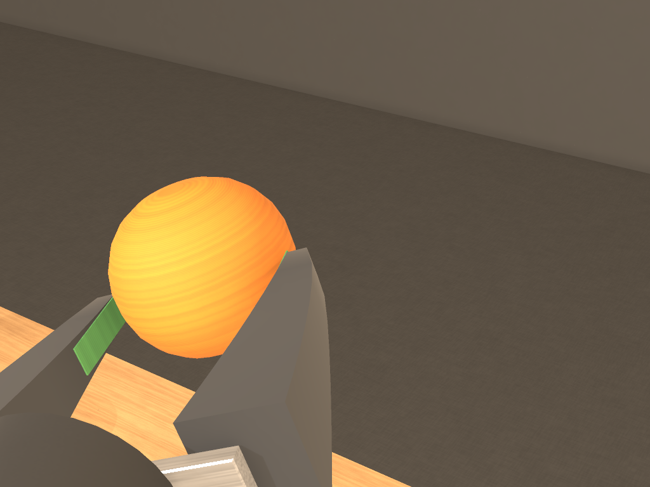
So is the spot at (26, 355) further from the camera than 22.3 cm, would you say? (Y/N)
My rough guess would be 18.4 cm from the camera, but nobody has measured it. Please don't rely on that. Y
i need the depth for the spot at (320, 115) 406.8 cm
